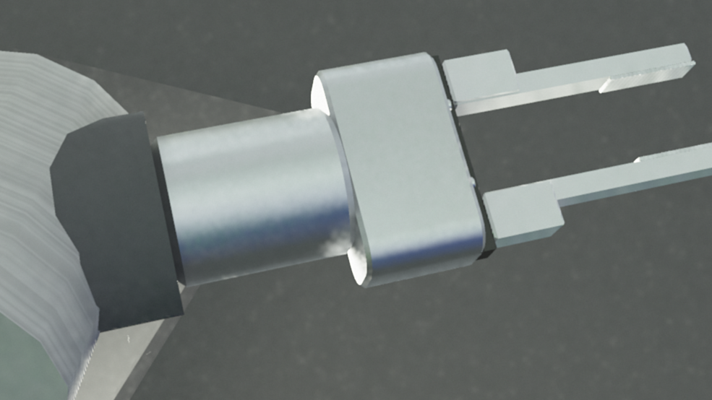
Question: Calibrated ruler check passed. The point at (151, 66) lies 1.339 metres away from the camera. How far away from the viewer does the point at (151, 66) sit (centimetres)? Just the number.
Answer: 133.9

